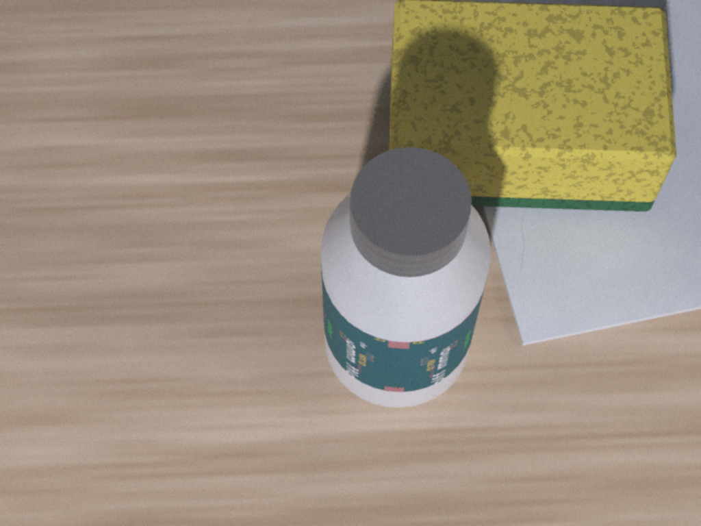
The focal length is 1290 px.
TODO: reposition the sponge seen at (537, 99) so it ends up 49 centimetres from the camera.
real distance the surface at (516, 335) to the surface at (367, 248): 10.2 centimetres
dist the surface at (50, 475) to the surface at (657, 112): 21.4 centimetres
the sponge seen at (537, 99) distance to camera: 39.6 centimetres
